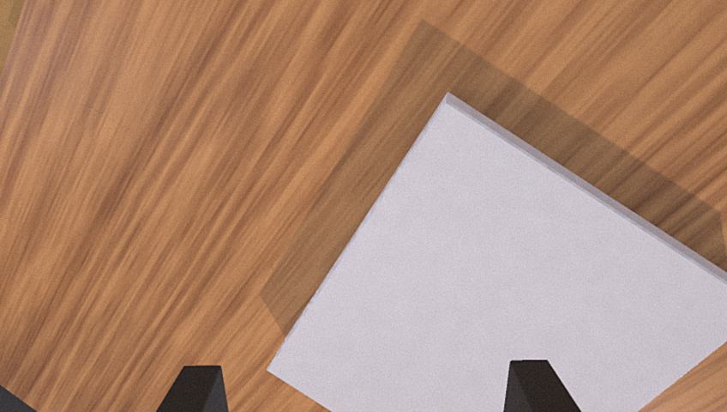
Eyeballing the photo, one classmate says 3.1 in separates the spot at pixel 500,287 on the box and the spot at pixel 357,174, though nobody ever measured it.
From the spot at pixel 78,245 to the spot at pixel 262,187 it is 4.4 in.
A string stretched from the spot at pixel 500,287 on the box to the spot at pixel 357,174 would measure 2.8 in.
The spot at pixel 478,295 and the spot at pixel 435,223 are 1.3 in apart.
